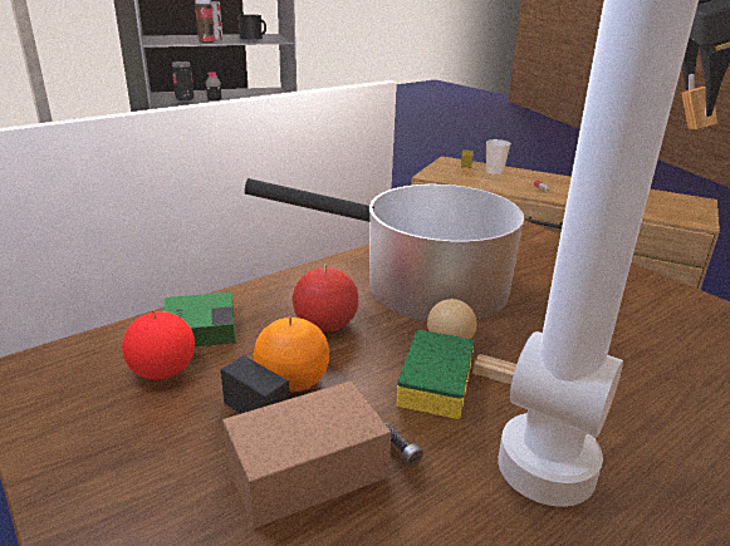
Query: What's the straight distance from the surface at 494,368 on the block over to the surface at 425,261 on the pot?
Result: about 150 millimeters
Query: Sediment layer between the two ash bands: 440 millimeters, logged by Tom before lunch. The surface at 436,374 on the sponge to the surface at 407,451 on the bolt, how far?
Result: about 98 millimeters
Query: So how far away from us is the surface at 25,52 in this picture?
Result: about 3250 millimeters
